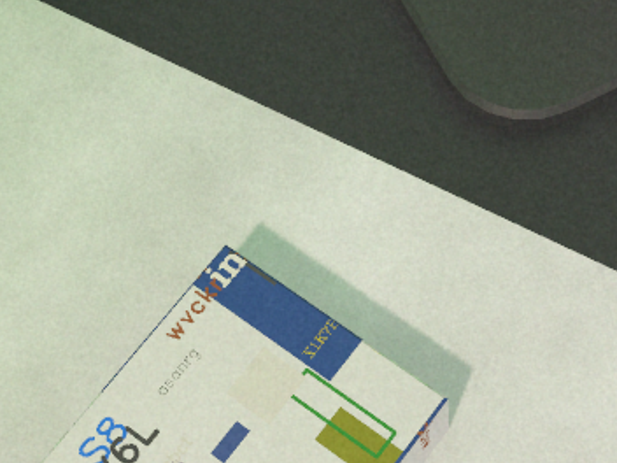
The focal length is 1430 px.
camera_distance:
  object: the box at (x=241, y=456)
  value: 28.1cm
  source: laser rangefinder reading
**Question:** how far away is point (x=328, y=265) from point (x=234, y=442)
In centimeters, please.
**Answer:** 5.4

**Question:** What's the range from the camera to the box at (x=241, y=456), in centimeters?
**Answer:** 28.1

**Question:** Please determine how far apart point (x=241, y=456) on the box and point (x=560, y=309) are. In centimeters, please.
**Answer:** 7.9

